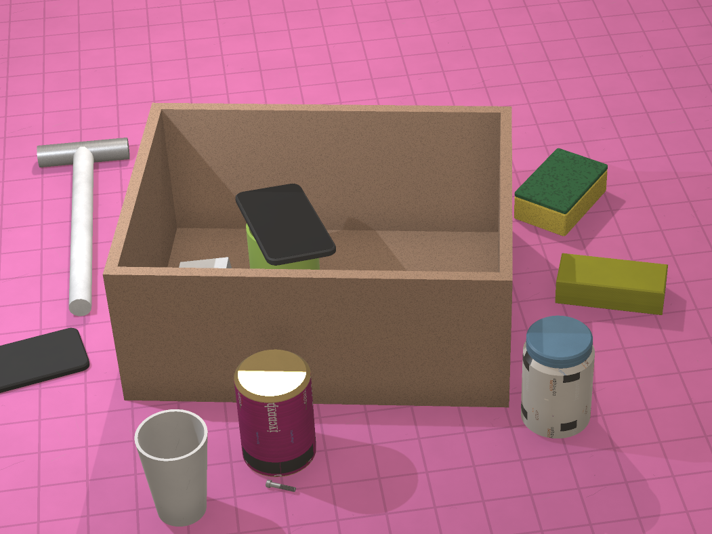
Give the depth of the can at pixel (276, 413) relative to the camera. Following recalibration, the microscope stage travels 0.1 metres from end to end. It's 1.62 metres away.
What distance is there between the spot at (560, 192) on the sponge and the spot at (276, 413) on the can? Around 0.51 metres, point to point.
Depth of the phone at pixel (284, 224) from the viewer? Estimated at 1.82 metres.
